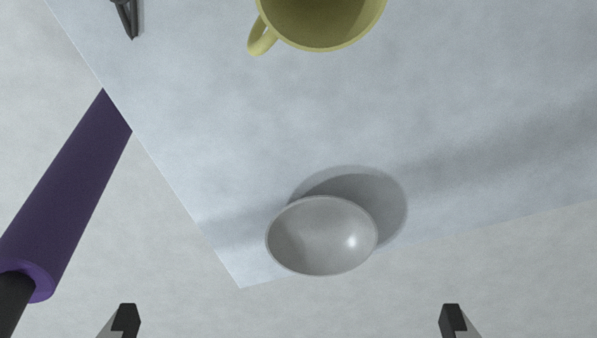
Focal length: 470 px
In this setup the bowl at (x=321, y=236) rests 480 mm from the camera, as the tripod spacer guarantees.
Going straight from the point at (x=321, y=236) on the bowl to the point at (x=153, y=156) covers 184 mm.
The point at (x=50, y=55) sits 911 mm from the camera.
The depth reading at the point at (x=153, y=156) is 420 mm.
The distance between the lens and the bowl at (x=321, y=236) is 480 mm.
